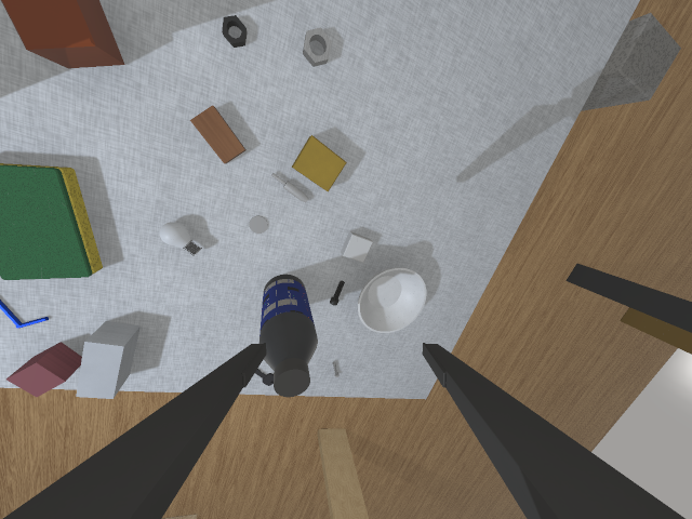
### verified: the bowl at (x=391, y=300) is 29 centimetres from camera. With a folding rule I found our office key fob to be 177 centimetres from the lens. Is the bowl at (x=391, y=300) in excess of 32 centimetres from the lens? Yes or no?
No

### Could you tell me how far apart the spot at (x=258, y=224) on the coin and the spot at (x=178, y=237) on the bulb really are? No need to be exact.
6 centimetres

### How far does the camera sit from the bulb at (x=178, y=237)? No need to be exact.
20 centimetres

